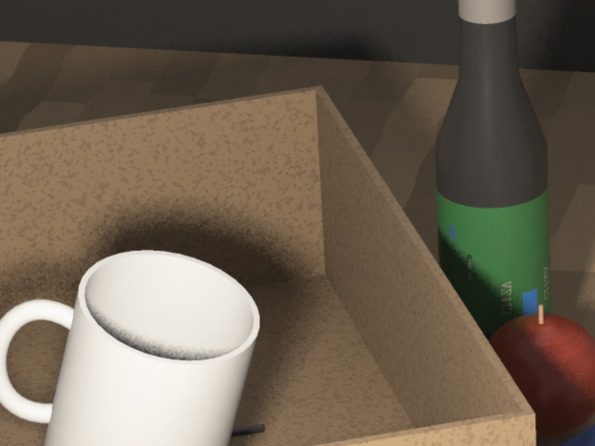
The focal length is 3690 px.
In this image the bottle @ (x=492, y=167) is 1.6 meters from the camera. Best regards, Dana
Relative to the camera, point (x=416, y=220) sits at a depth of 1.8 meters.
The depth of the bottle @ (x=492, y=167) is 1.6 meters.
